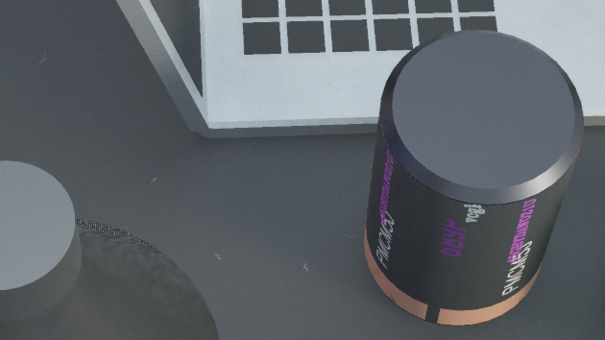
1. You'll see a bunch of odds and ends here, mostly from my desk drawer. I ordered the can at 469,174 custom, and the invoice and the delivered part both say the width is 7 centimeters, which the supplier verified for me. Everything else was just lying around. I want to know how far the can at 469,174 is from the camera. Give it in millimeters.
582 mm
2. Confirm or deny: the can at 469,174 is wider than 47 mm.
Yes
